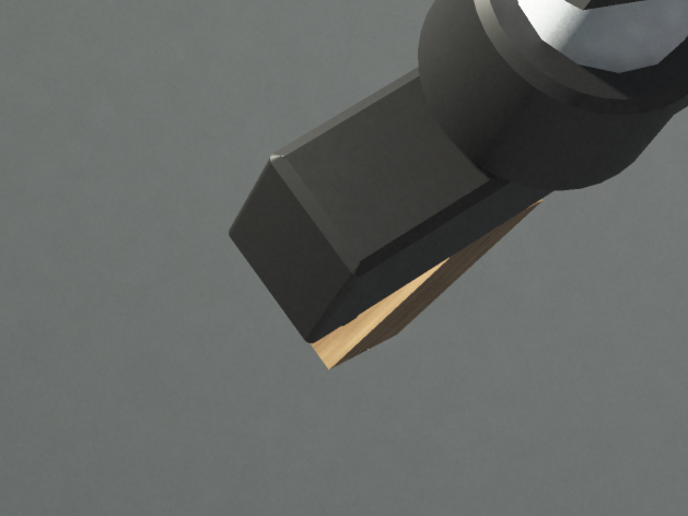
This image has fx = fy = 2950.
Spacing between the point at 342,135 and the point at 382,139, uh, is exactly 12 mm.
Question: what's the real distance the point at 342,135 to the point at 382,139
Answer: 12 mm

